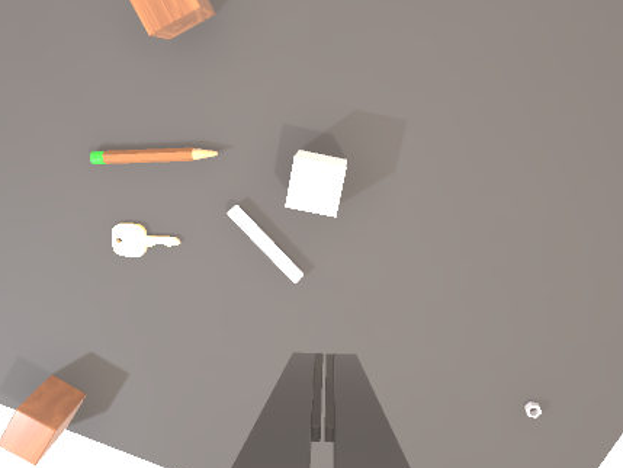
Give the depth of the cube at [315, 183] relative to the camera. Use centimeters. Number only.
30.7
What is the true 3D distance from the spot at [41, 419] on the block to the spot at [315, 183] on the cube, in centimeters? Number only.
24.9
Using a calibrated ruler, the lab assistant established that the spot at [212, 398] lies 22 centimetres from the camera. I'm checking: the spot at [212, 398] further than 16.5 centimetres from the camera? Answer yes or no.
Yes
